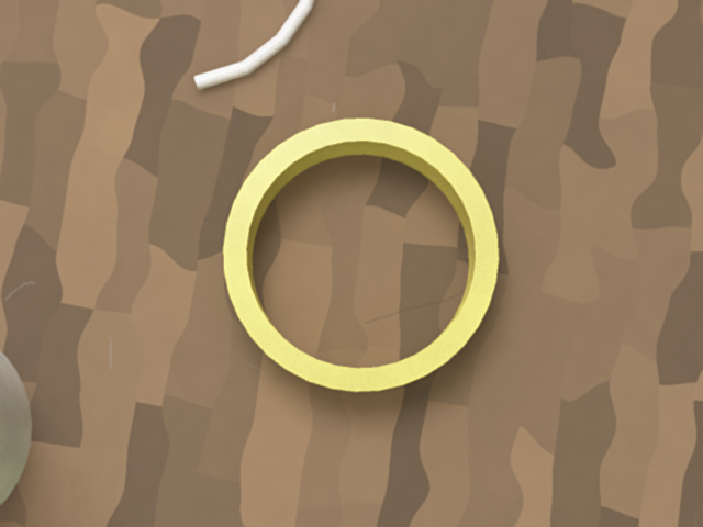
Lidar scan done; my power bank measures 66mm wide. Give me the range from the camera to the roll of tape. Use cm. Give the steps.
Physical span ~ 9.1 cm
Edges: (238, 193), (483, 315)
Span in pixels = sqrt((483 - 238)**2 + (315 - 193)**2) = 274 px
Focal length ~ 1260 px
Depth = focal length * physical span / span in pixels = 1260 * 9.1 / 274 = 41.8 cm
